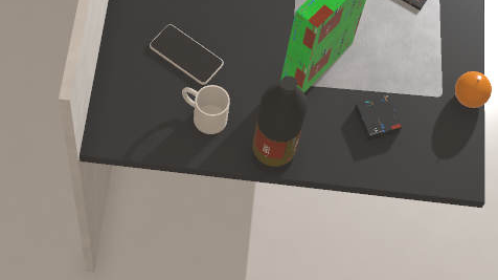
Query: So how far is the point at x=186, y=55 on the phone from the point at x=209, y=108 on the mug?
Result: 0.13 meters
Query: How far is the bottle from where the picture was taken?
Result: 2.04 meters
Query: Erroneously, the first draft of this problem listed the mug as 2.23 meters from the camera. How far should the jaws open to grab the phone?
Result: 0.07 meters
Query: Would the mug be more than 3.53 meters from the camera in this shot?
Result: no
